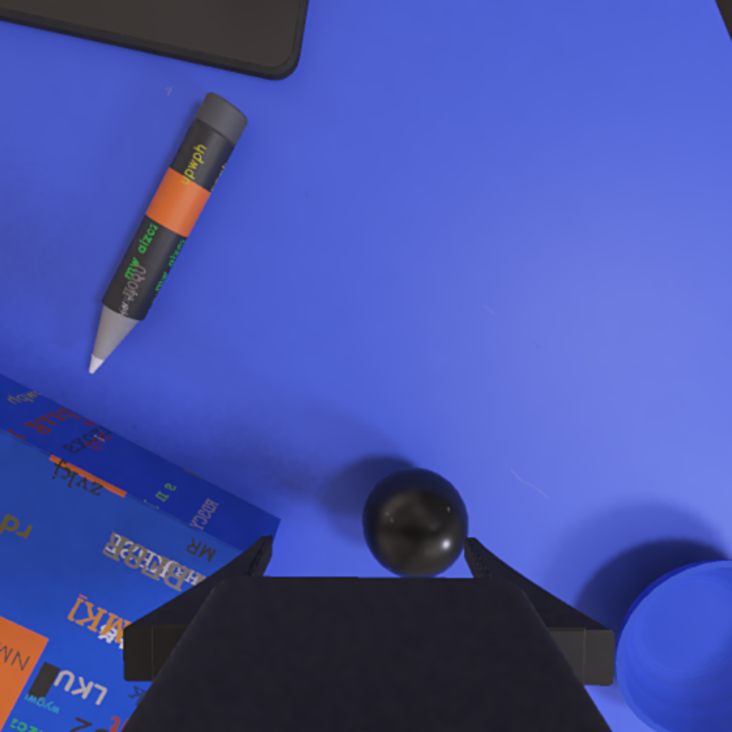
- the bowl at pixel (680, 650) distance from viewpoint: 22.1 centimetres
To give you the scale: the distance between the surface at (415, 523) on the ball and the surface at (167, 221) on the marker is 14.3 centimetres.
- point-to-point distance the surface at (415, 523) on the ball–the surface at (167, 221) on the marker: 14.3 centimetres
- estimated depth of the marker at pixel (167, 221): 17.3 centimetres
